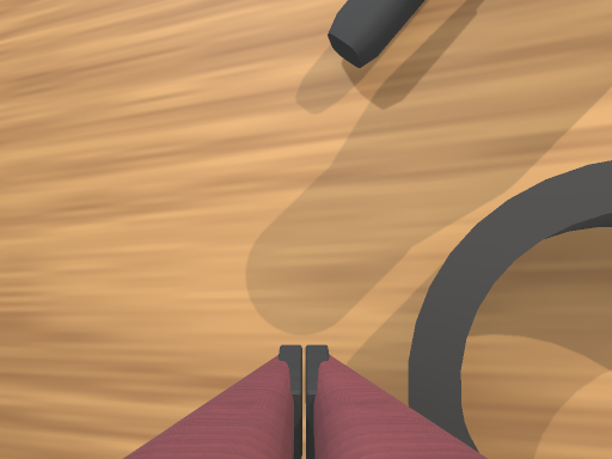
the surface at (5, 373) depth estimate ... 15.1 centimetres
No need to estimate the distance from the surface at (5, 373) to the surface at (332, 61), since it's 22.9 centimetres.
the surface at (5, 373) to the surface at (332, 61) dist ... 22.9 centimetres
